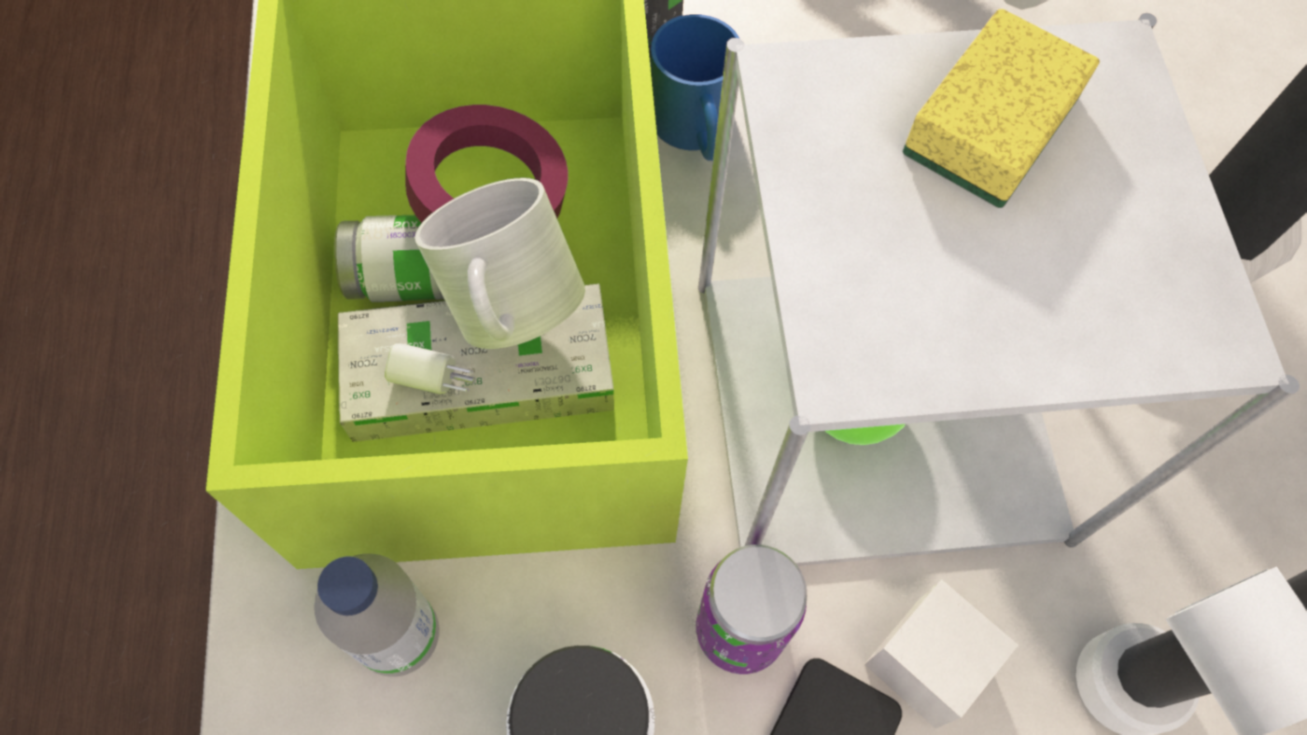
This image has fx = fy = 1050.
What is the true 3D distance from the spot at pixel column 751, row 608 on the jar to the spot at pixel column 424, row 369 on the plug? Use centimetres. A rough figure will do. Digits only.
27
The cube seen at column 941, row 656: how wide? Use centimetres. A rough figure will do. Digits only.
6
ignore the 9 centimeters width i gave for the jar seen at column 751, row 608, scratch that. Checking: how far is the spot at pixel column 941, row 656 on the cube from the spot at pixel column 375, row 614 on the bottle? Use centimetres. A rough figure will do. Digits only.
34
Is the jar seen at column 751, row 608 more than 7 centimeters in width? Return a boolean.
false
